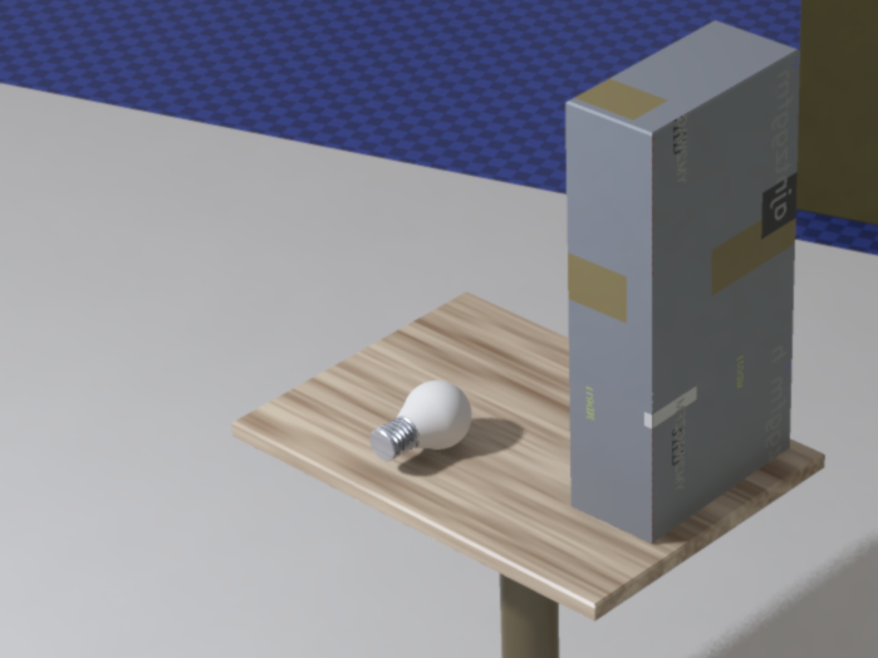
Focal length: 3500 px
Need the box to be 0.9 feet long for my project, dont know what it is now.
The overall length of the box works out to 0.6 feet.
